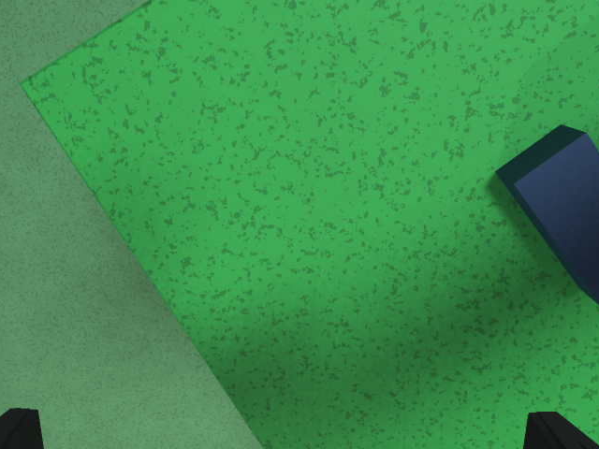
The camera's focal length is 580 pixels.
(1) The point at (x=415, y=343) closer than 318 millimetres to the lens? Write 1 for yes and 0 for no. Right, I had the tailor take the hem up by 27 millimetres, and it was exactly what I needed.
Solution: 0
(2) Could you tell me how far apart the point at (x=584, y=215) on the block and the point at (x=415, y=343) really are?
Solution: 130 millimetres
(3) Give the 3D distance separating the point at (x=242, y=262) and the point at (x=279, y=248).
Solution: 25 millimetres
